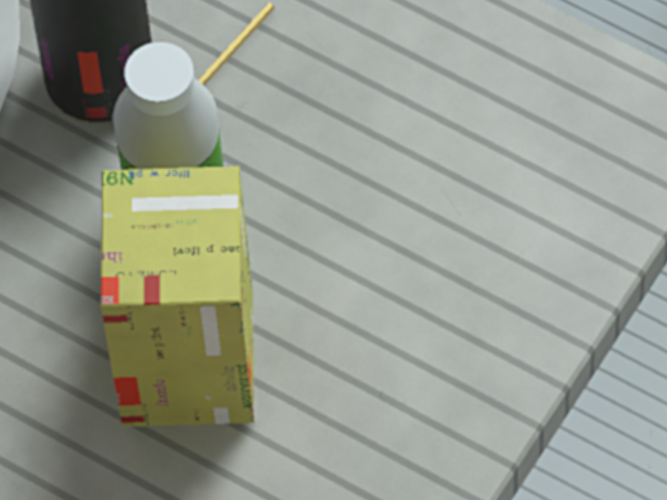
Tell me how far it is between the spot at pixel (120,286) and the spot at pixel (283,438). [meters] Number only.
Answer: 0.14
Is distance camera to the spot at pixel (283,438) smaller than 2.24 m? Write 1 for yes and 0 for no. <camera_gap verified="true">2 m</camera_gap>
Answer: 1
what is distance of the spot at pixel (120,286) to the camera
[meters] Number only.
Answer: 1.9
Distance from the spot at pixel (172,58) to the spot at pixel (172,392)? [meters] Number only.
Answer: 0.15
